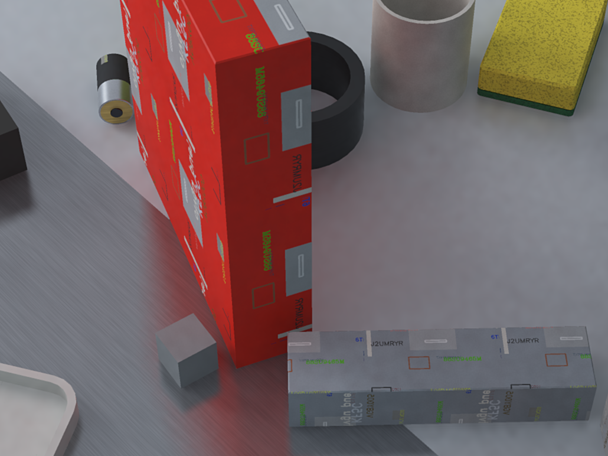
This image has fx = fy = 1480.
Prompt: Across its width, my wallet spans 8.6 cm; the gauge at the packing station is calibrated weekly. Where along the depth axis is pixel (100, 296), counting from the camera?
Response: 99.2 cm.

